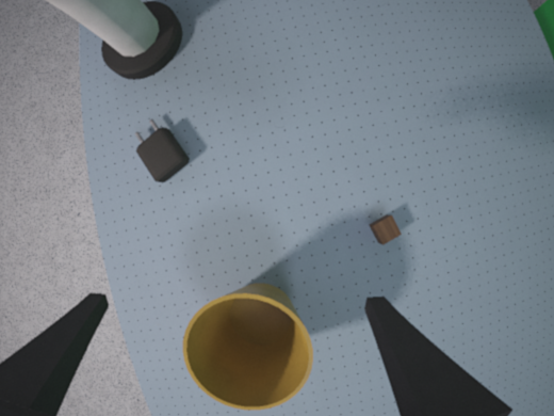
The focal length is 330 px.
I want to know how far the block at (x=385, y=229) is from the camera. 272 mm
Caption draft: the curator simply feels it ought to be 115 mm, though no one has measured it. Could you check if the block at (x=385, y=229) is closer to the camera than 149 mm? No
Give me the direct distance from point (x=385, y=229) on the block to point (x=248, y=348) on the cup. 162 mm
